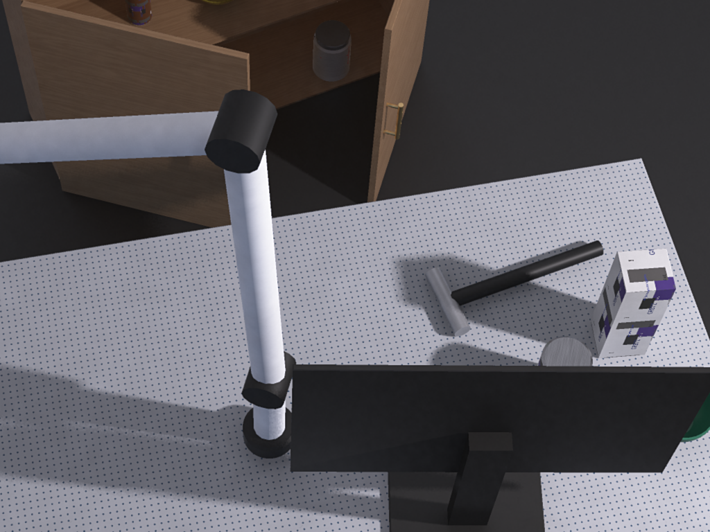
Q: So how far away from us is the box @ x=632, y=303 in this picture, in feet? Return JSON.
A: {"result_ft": 7}
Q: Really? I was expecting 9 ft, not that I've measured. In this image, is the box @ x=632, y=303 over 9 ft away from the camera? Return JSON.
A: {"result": false}
